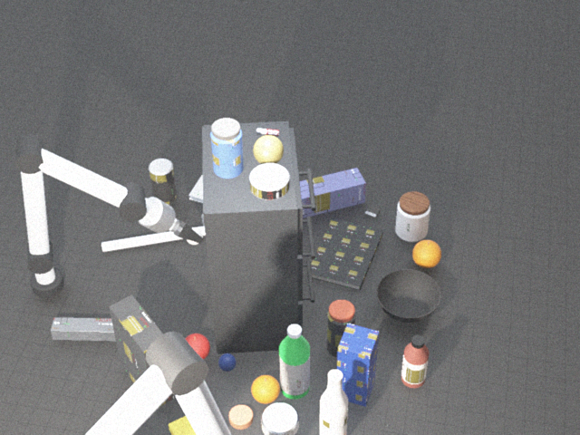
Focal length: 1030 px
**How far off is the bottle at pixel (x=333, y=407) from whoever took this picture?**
2.2m

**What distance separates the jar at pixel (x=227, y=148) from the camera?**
2.16m

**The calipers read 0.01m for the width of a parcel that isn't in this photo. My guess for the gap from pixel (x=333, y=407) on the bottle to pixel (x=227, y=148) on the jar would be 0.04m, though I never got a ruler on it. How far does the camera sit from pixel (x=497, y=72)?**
3.27m

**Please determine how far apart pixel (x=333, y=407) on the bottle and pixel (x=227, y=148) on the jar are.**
0.6m

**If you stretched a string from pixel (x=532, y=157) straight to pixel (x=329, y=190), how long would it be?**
0.64m

